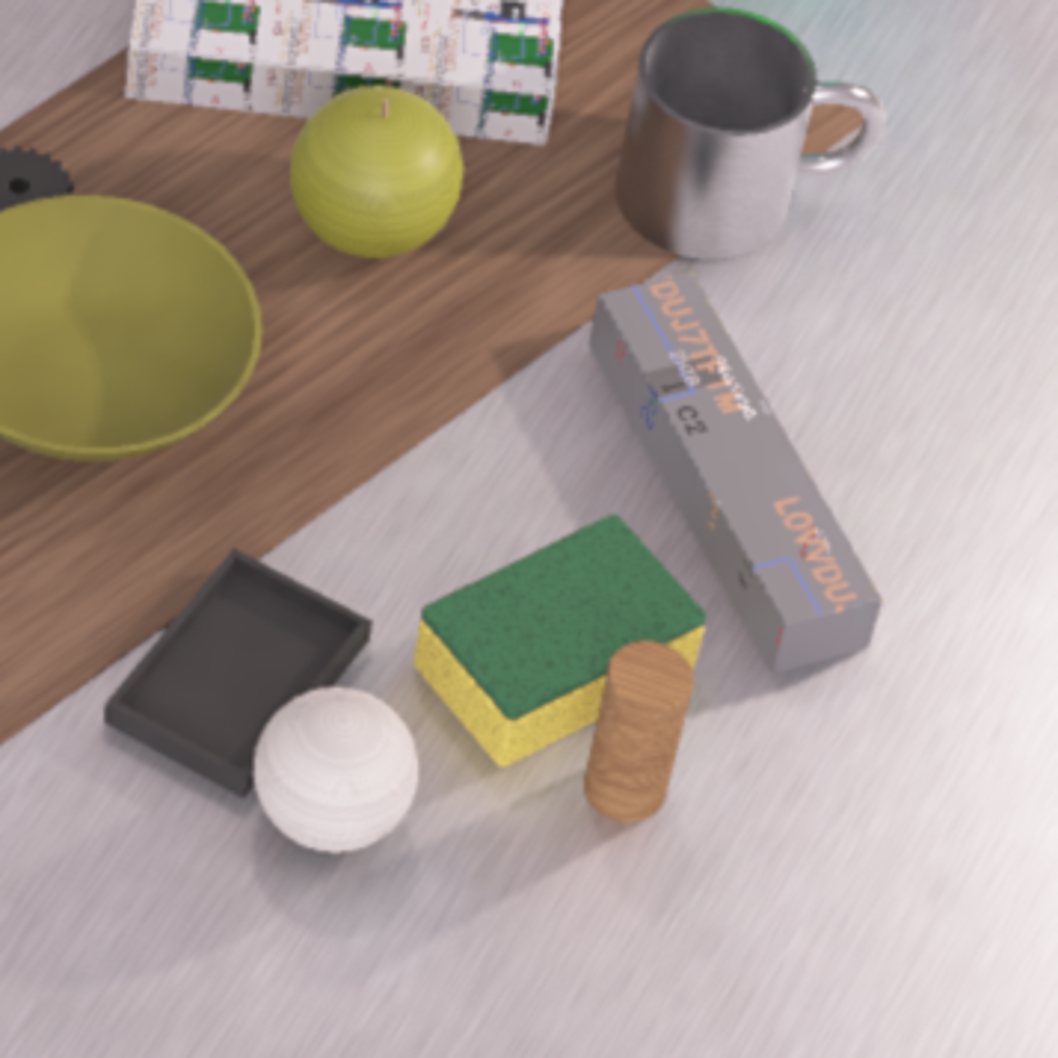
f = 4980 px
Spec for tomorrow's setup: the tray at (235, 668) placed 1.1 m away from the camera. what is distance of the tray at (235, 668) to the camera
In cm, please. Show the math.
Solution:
Actual span ≈ 6.1 cm
Edges: (174, 620), (283, 707)
Apparent span = √((283 - 174)² + (707 - 620)²) = 139 px
Distance from the camera = focal length × actual span / apparent span = 4980 × 6.1 / 139 = 218.5 cm
